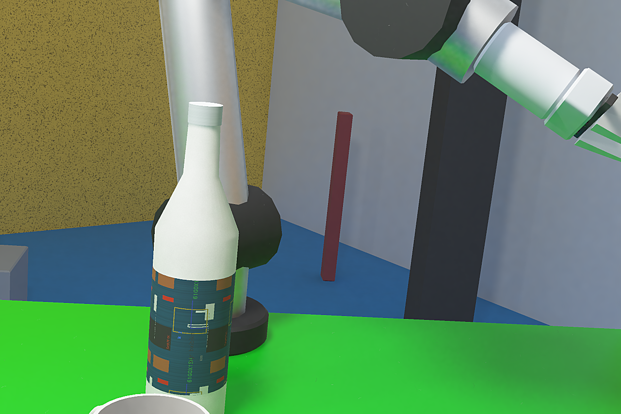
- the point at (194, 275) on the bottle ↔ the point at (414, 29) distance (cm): 28.1
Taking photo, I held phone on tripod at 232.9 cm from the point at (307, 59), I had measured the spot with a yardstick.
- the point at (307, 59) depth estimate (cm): 232.9
